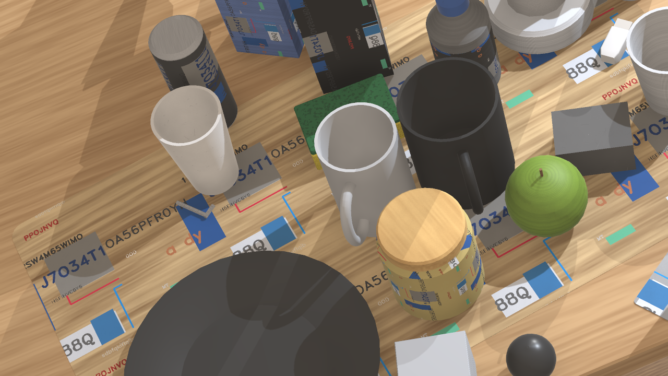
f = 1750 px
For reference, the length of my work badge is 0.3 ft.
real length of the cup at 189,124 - 0.4 ft
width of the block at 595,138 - 0.2 ft
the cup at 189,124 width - 0.2 ft
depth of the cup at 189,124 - 5.5 ft
